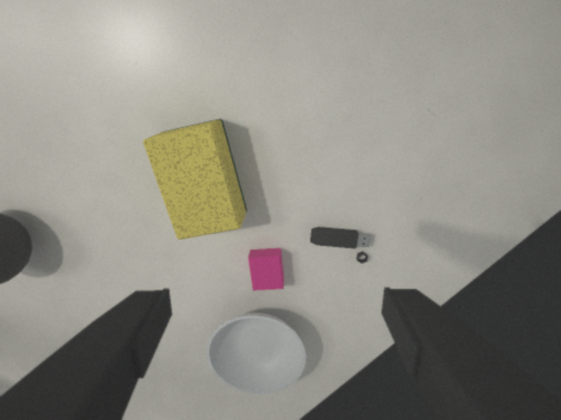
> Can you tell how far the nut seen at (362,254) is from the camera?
32.8 cm.
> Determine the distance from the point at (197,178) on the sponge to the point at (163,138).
3.8 cm.
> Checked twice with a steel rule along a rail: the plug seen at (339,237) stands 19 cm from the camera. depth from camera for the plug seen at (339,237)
19 cm.
